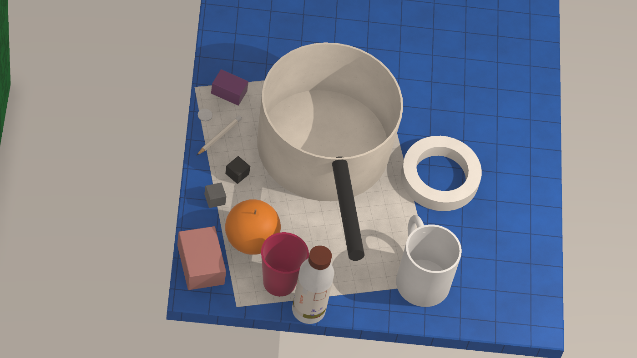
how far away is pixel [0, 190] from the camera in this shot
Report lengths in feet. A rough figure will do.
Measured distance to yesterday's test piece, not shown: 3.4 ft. 12 ft.
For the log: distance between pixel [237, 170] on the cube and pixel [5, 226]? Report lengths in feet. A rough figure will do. 3 ft.
